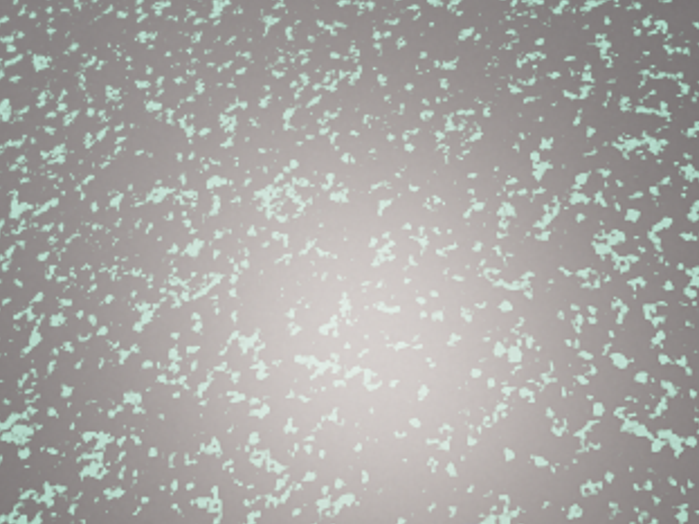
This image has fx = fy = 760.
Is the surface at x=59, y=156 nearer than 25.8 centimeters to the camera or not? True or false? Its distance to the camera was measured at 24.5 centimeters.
True
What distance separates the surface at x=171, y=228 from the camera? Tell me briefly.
Depth: 22.1 centimeters.
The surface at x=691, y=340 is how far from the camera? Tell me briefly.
16.7 centimeters.
